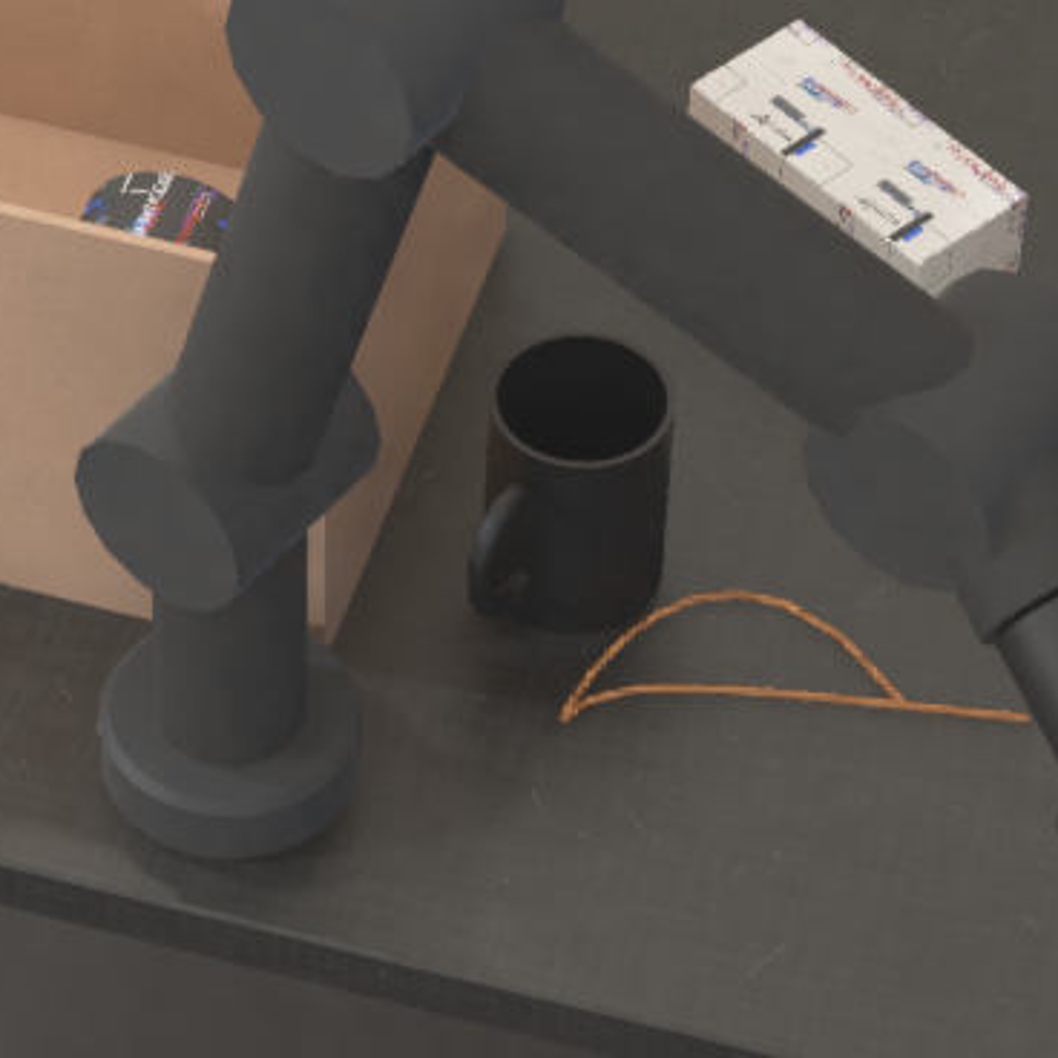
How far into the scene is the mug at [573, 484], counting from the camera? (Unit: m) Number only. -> 2.25
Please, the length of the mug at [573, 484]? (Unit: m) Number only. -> 0.12
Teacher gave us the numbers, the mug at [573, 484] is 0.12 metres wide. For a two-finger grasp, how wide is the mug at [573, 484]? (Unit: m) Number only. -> 0.12
